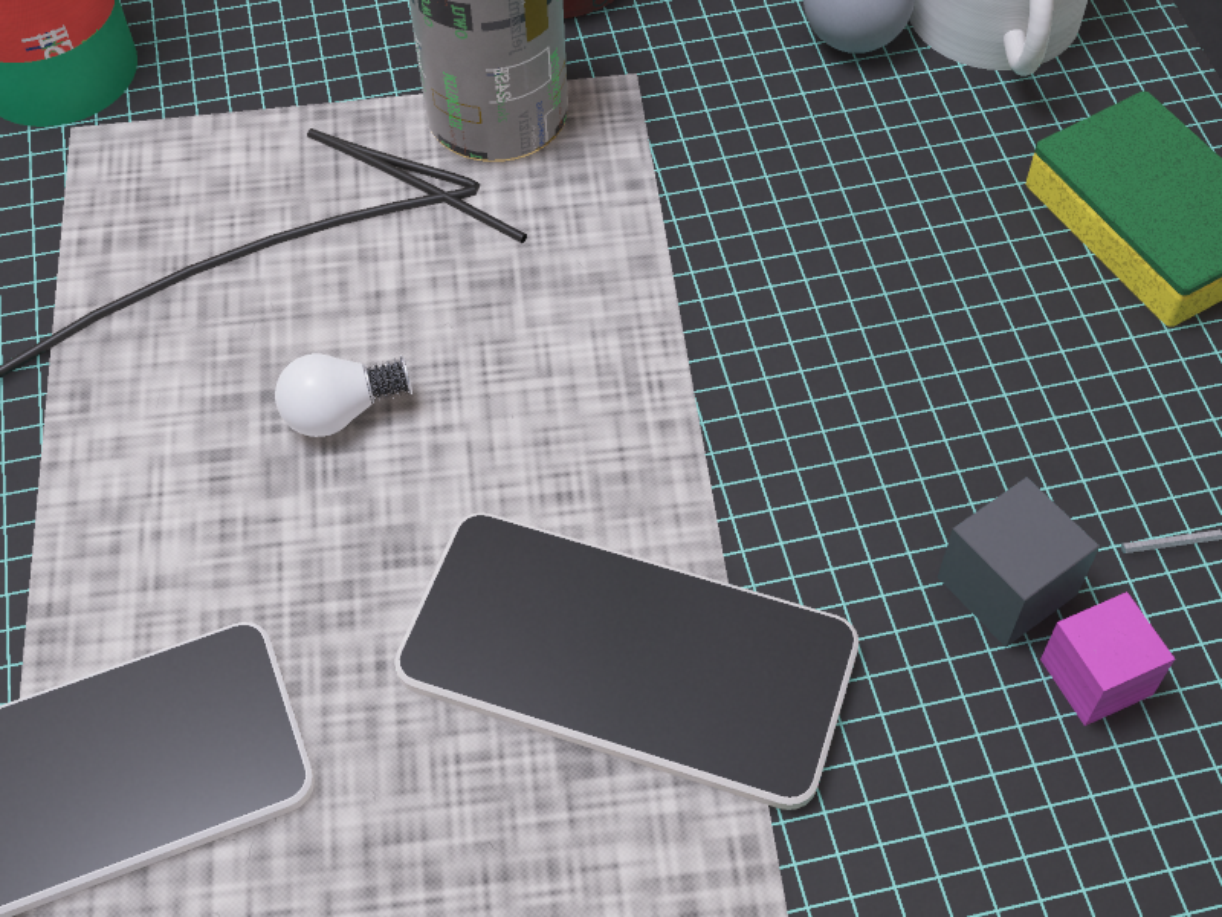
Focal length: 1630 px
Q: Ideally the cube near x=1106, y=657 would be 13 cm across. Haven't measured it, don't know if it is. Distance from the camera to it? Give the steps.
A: Real size ~ 4.0 cm
Edges: (1061, 687), (1153, 627)
Size in pixels = sqrt((1153 - 1061)**2 + (687 - 627)**2) = 110 px
Distance from the camera = focal length * real size / size in pixels = 1630 * 4.0 / 110 = 59.3 cm
